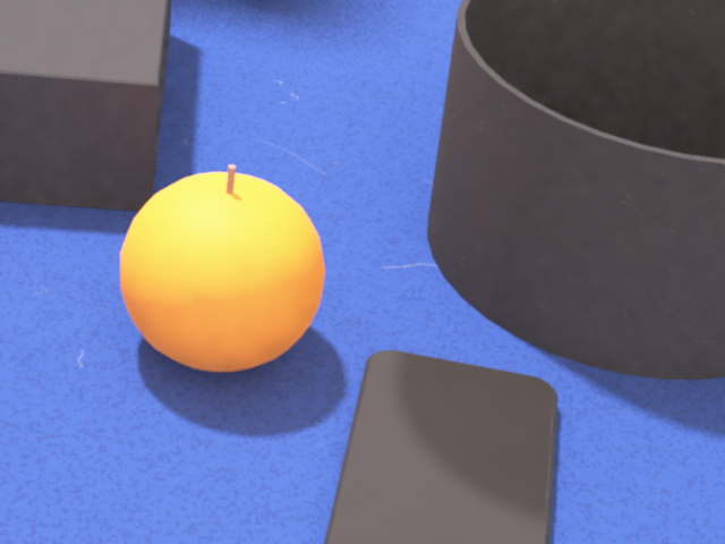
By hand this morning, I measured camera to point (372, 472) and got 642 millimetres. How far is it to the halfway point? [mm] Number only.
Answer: 321
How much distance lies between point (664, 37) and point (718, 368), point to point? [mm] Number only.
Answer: 217
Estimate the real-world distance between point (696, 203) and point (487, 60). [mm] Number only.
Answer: 192
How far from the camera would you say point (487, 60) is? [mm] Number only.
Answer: 830
